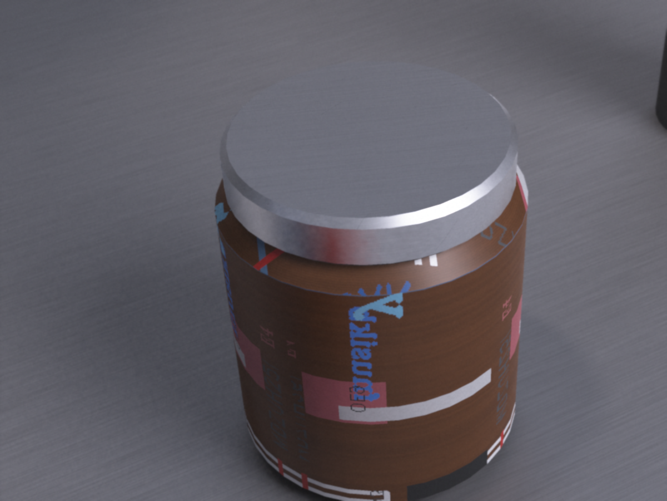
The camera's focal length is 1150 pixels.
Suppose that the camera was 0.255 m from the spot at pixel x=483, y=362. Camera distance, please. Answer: 0.255 m
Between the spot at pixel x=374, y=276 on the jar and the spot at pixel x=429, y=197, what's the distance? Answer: around 0.019 m
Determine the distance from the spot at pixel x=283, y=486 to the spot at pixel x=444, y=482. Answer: around 0.041 m
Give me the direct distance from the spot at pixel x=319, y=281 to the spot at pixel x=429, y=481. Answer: around 0.065 m
